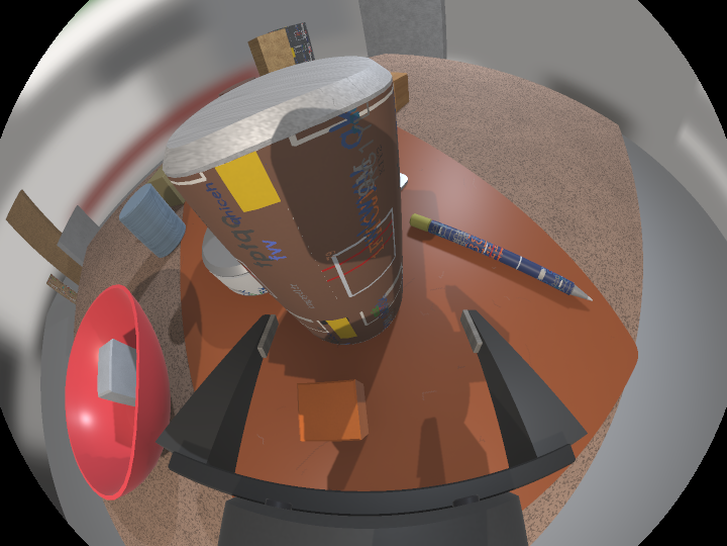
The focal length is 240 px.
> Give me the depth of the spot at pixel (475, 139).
Measured from the camera, the spot at pixel (475, 139) is 9.1 inches away.
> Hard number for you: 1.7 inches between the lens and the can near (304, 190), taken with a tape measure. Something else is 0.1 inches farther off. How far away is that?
Going by the figure you gave, it's 1.8 inches.
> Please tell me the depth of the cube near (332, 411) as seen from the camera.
The depth of the cube near (332, 411) is 3.6 inches.
